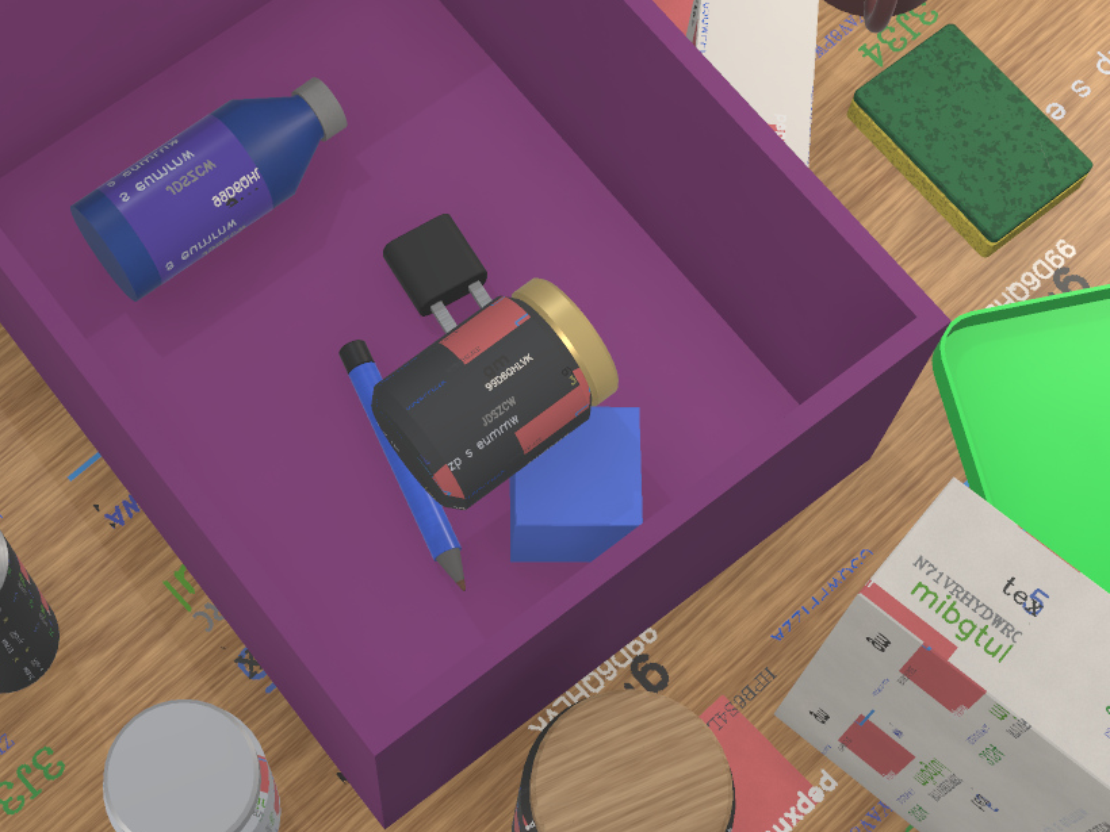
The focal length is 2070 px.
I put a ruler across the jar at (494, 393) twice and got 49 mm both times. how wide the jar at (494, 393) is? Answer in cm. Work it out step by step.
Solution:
Real span = 4.9 cm, as given
Answer: 4.9 cm
